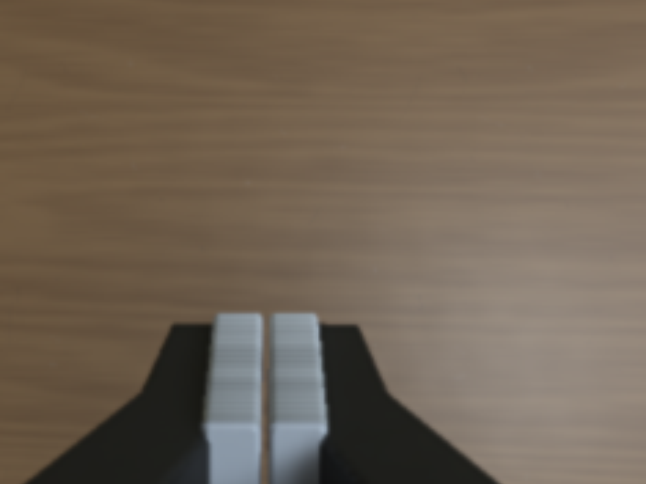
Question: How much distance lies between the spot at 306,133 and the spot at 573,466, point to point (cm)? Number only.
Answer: 15.8

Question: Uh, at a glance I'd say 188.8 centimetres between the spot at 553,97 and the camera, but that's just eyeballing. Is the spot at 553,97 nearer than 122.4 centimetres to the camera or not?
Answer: Yes

